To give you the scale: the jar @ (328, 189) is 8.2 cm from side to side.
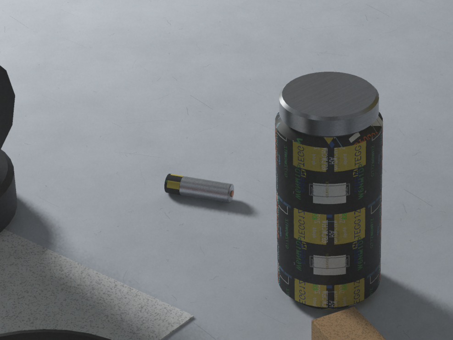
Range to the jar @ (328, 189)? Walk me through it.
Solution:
Physical size = 8.2 cm (from the question)
Endpoints: (276, 190), (381, 190)
Size in pixels = 381 - 276 = 105 px
Focal length: about 1830 px
Distance from the camera = focal length * physical size / size in pixels = 1830 * 8.2 / 105 = 142.9 cm
